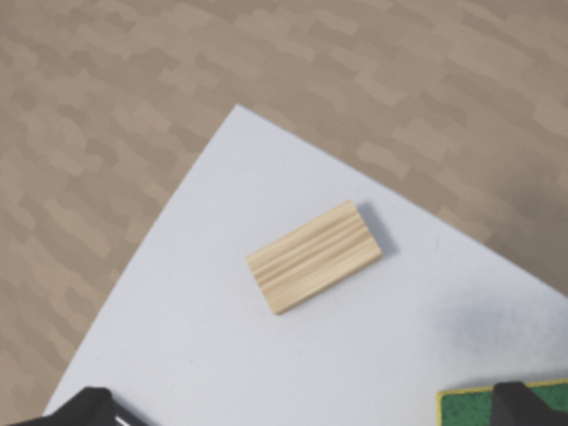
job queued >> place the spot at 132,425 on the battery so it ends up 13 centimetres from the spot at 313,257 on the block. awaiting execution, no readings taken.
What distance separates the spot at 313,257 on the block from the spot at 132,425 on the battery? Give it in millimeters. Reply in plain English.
About 172 mm, straight-line.

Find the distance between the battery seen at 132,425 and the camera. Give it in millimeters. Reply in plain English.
That's 335 mm.

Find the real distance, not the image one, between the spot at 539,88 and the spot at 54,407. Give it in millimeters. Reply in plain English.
Roughly 1338 mm.

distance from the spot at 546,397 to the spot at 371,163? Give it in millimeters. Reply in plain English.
About 1061 mm.

